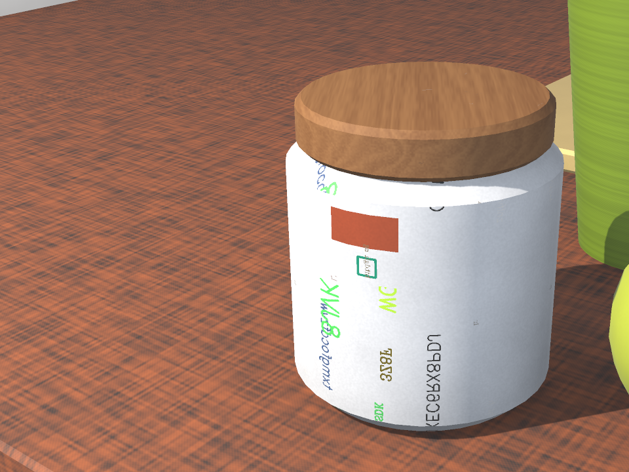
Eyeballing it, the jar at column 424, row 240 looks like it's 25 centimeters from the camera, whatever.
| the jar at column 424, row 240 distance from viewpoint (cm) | 27 |
